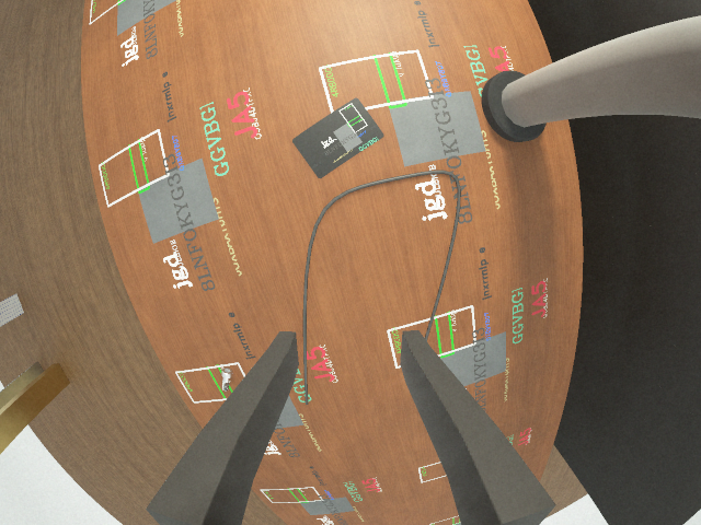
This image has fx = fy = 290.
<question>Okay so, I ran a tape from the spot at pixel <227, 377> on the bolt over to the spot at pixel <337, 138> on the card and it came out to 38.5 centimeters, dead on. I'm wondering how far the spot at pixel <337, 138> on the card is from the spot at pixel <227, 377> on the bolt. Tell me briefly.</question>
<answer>Using the given value, 38.5 centimeters.</answer>
